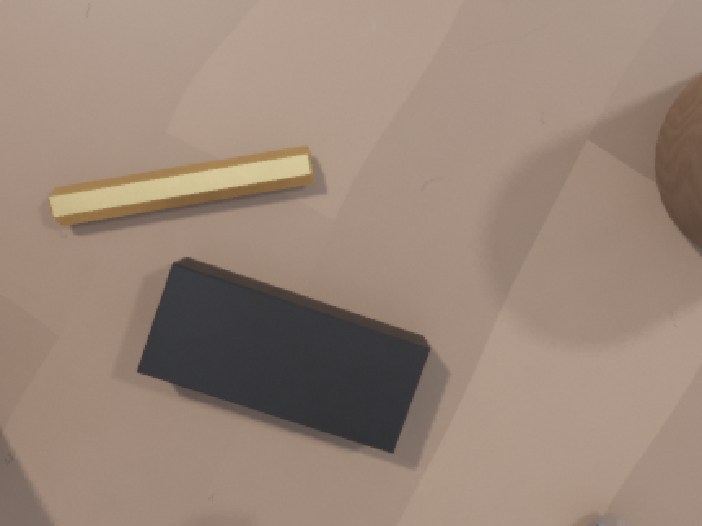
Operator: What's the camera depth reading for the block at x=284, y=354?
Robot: 160mm
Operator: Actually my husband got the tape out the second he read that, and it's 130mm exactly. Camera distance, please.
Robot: 130mm
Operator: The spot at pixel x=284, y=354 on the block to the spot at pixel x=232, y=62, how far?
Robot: 57mm
